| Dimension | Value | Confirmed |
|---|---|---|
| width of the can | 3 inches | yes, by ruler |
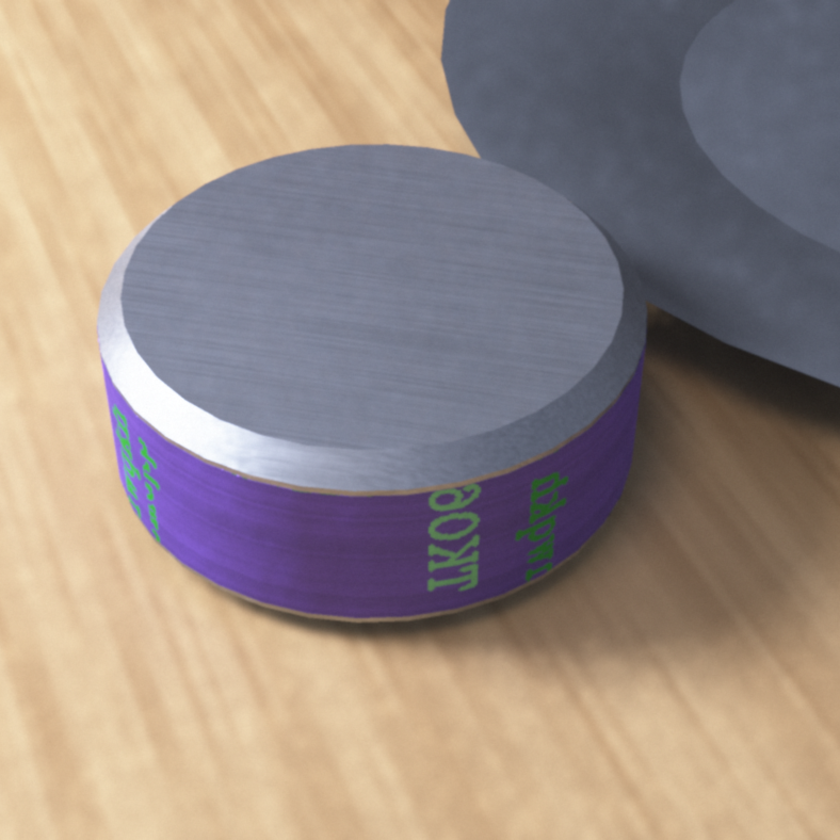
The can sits 9.2 inches from the camera.
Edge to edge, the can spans 3 inches.
